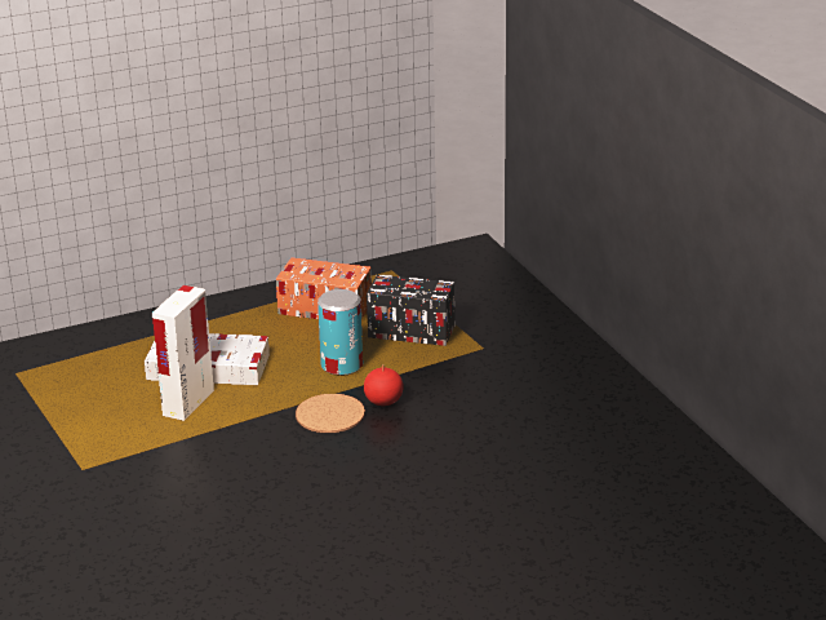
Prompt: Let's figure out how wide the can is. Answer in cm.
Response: 6cm

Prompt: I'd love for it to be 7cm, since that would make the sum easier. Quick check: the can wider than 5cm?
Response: yes

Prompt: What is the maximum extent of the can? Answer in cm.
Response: 13cm

